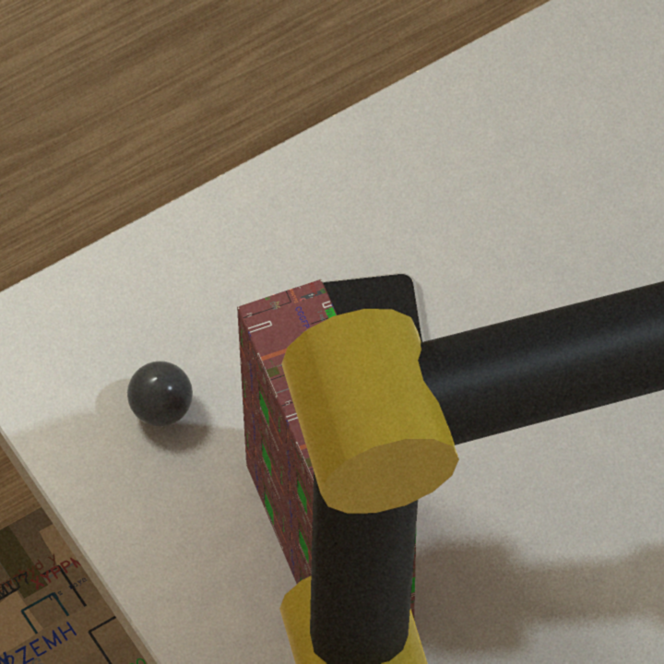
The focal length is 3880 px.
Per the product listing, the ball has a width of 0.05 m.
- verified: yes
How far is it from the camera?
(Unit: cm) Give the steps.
Physical span ~ 5.0 cm (given)
Edge pixels: (127, 393), (192, 393)
Span in pixels = 192 - 127 = 65 px
Depth = focal length * physical span / span in pixels = 3880 * 5.0 / 65 = 298.5 cm
